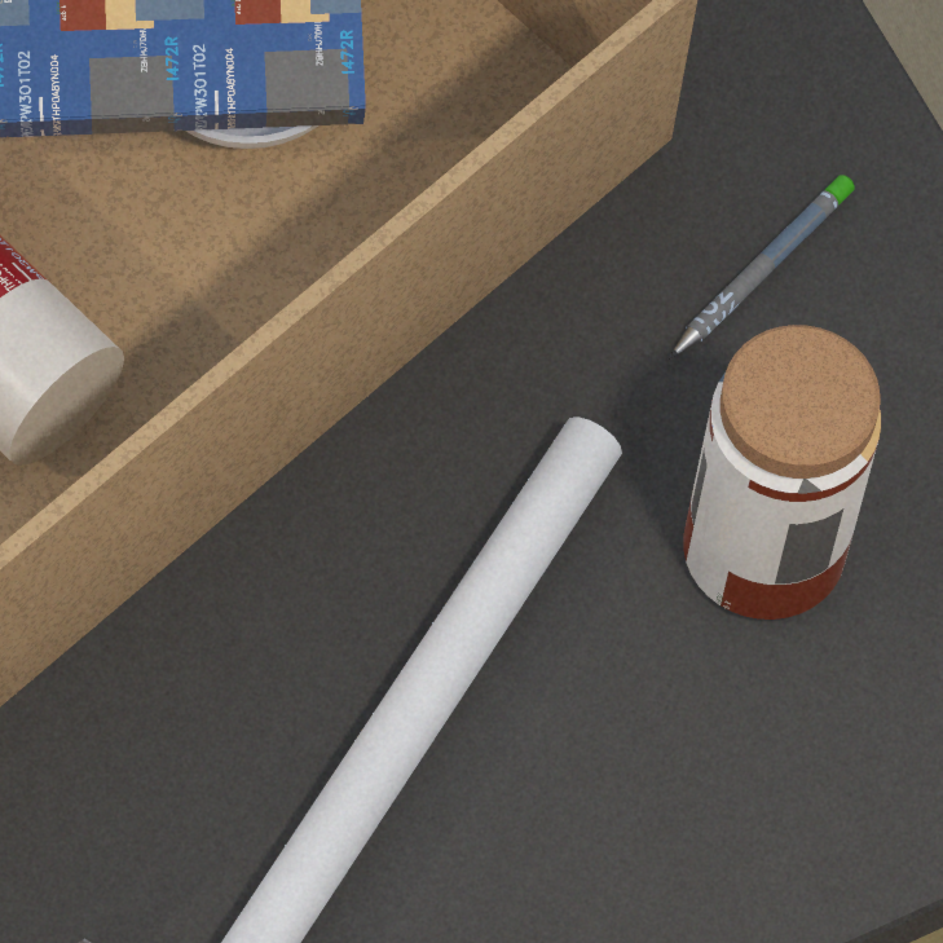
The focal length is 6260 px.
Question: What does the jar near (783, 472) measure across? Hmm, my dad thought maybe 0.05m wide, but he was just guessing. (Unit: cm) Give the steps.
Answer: Distance from the camera: about 230.7 cm
Edges: (701, 454), (864, 490)
Size in the image = sqrt((864 - 701)^2 + (490 - 454)^2) = 167 px
Actual size = distance from the camera * size in the image / focal length = 230.7 * 167 / 6260 = 6.2 cm
